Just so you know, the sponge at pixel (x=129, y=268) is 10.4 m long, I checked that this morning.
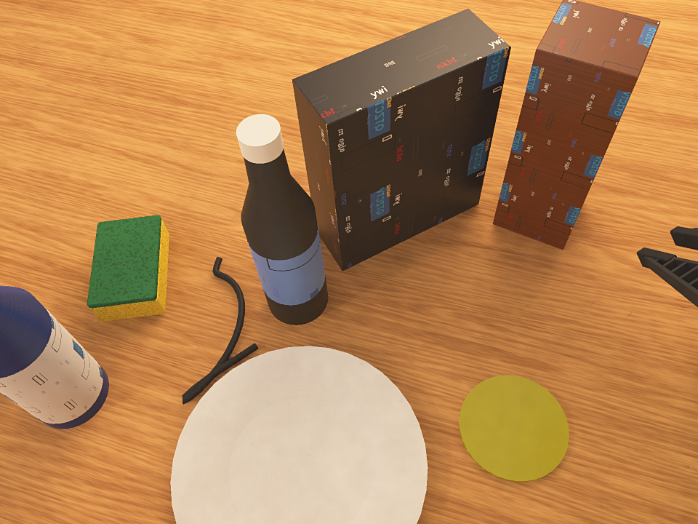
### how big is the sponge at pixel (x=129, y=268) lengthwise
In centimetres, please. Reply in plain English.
That 10.4 m doesn't fit this picture. I'd estimate 10.4 cm.

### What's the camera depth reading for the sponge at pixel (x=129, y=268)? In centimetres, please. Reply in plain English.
Somewhere near 59.9 cm.

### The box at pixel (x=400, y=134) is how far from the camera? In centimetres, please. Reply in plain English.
It's roughly 50.6 cm from the lens.

